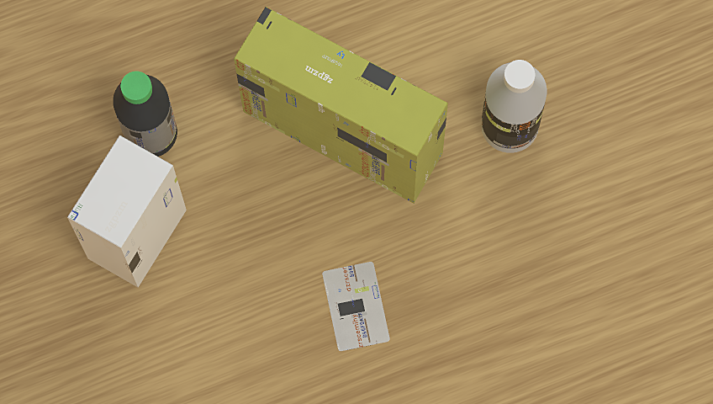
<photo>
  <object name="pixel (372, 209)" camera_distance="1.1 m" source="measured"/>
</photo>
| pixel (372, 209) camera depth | 1.1 m |
